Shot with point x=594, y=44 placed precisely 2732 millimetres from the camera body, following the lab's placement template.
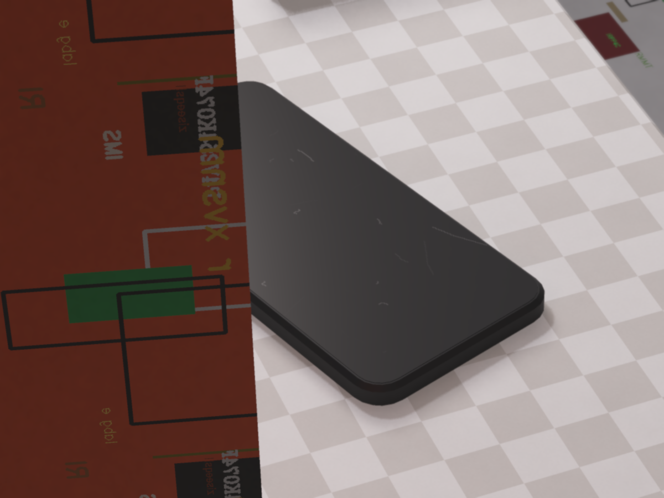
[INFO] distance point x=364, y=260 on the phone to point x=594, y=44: 1878 millimetres
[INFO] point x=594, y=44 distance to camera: 2732 millimetres
